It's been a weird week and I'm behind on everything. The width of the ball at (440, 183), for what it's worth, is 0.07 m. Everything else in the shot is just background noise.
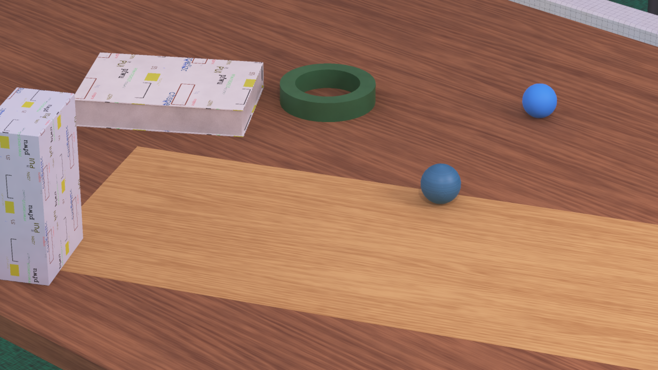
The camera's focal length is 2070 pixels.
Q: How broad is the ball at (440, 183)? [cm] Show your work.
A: Physical size ≈ 7.0 cm (as stated)
No estimate is needed, so the answer is 7.0 cm.
